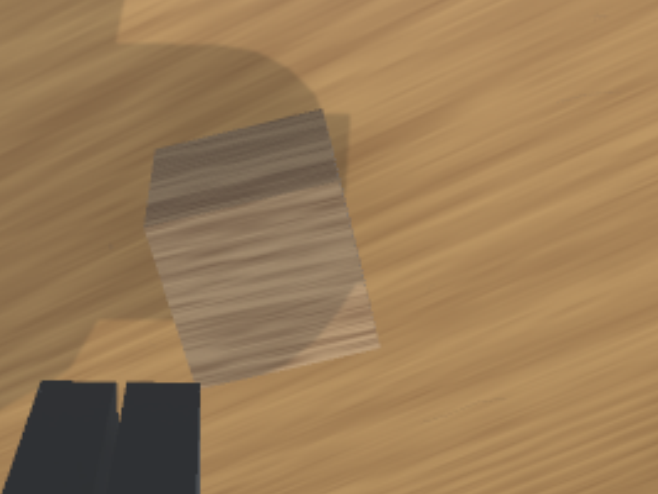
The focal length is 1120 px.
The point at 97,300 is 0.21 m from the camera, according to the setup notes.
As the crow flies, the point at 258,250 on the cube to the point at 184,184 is 0.018 m.
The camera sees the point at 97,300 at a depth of 0.21 m.
